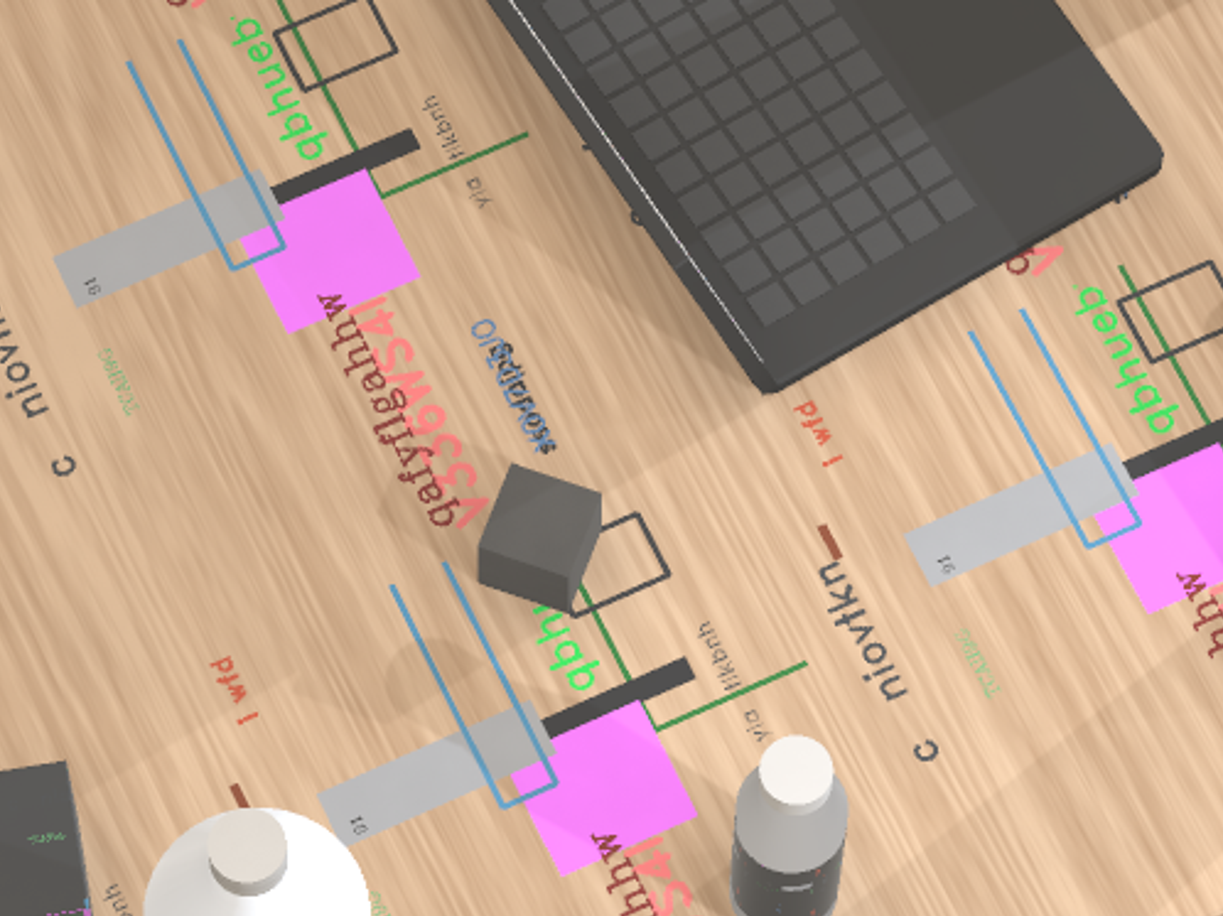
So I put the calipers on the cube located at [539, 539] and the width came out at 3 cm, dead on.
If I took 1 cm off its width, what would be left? 2 cm
